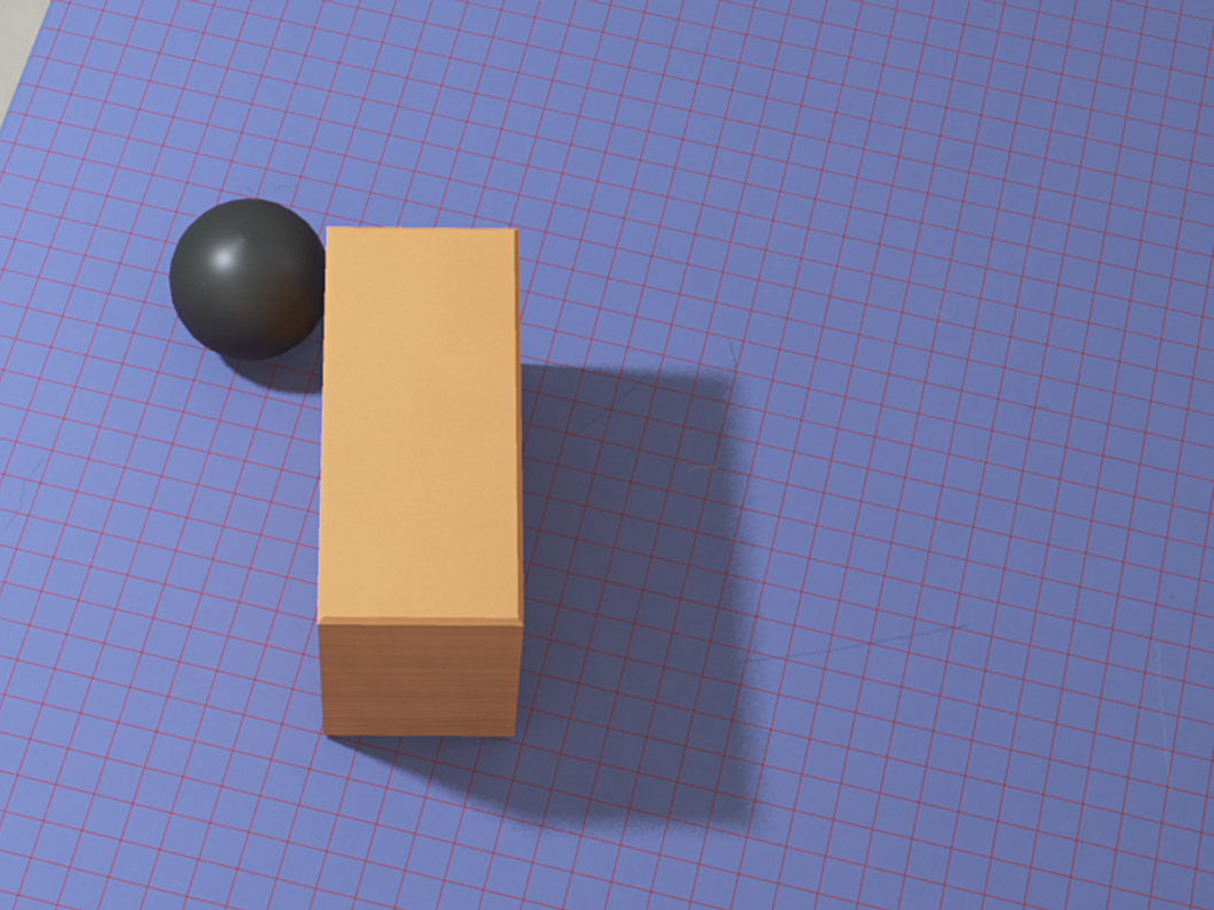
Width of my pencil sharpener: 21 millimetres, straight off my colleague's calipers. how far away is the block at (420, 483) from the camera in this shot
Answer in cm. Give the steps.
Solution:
Actual size ≈ 4.9 cm
Endpoints: (321, 480), (520, 482)
Apparent size = √((520 − 321)² + (482 − 480)²) = 199 px
Focal length ≈ 3070 px
Depth = focal length × actual size / apparent size = 3070 × 4.9 / 199 = 75.6 cm
